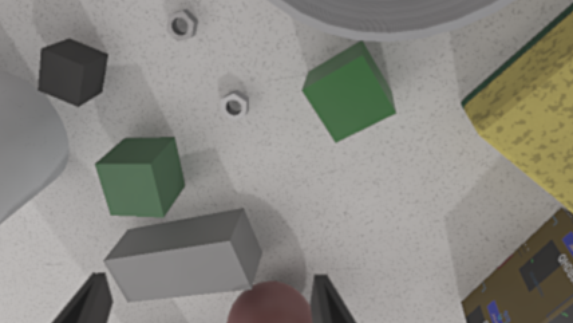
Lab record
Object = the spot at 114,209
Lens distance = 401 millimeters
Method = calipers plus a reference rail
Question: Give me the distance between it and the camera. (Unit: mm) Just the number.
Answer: 401

